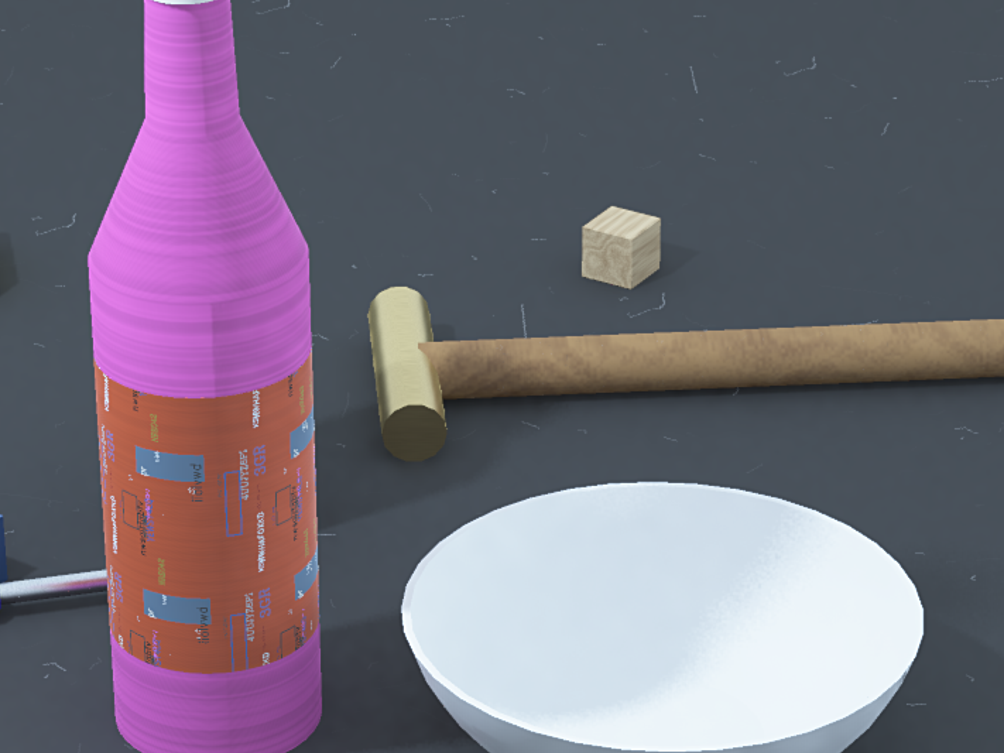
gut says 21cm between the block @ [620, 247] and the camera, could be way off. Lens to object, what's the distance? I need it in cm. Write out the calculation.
True span ≈ 3.6 cm
Edges: (582, 238), (658, 257)
Span in the image = √((658 − 582)² + (257 − 238)²) = 78 px
Focal length ≈ 3710 px
Depth = focal length × true span ÷ span in the image = 3710 × 3.6 ÷ 78 = 171.2 cm
